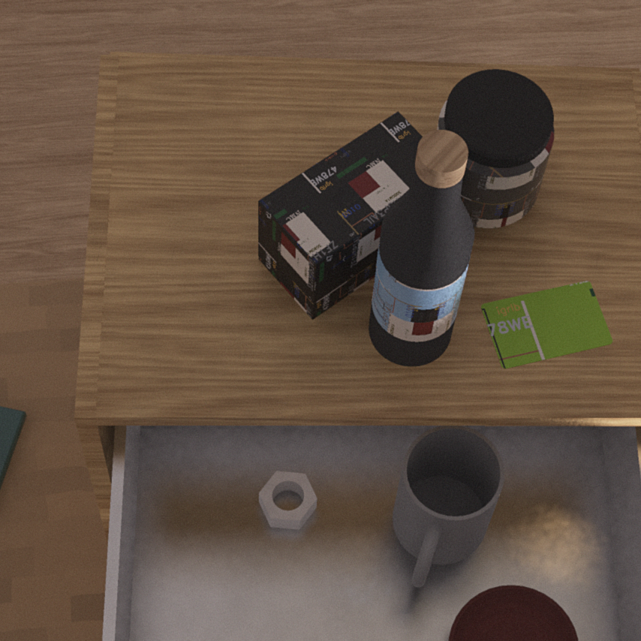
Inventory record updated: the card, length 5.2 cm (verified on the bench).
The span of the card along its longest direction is 5.2 cm.
